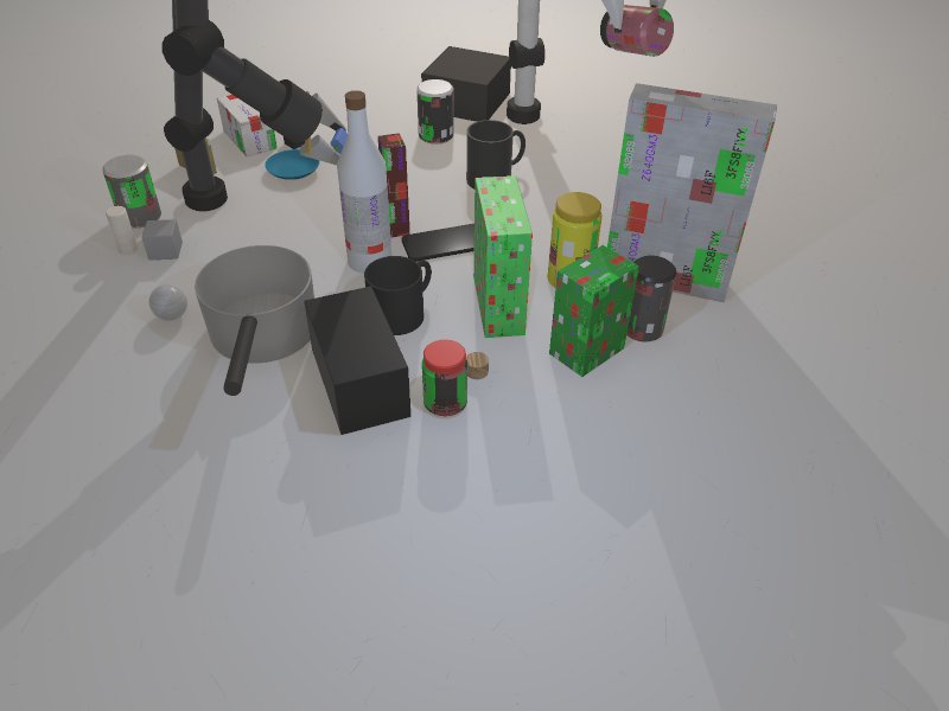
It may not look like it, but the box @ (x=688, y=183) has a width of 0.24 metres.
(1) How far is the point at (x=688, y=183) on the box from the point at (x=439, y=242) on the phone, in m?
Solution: 0.53 metres
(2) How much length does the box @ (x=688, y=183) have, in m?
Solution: 0.39 metres
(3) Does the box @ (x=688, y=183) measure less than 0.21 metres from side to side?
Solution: no
